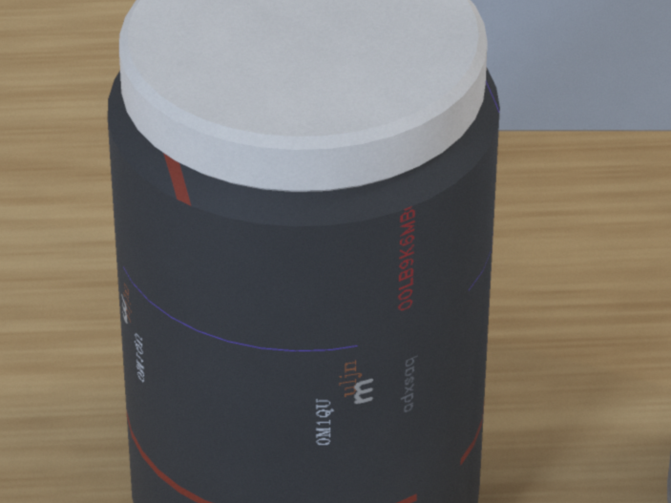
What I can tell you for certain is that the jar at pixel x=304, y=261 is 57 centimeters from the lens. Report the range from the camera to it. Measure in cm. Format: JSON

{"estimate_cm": 57}

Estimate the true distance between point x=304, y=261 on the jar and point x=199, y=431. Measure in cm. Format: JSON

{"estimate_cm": 6.3}

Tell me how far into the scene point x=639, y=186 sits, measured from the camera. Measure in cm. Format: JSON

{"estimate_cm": 78.1}

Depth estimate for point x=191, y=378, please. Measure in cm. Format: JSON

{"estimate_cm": 60.3}

